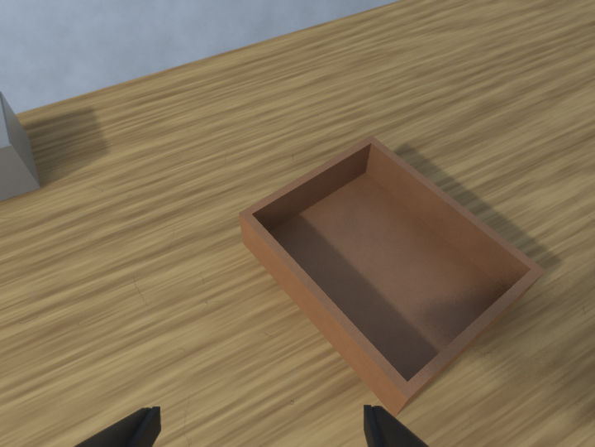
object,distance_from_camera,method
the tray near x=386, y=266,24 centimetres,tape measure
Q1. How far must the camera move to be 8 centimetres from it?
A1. 16 centimetres

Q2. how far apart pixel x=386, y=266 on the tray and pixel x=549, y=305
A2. 8.4 centimetres

